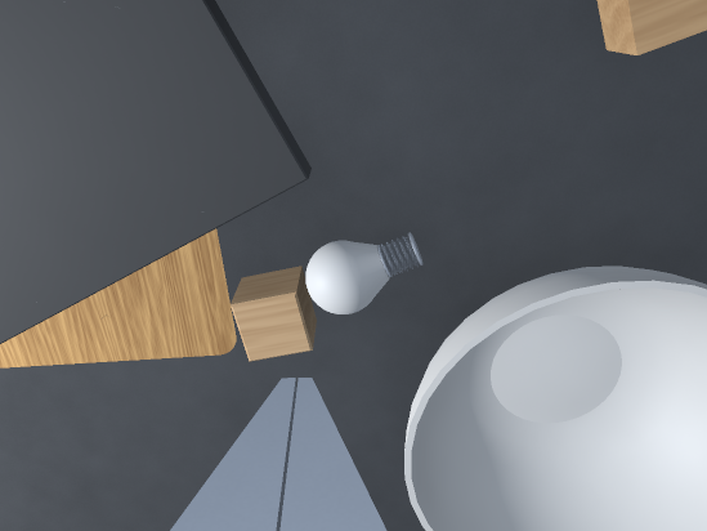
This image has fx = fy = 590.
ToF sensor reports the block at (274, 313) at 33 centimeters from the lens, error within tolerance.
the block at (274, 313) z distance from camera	33 centimeters.
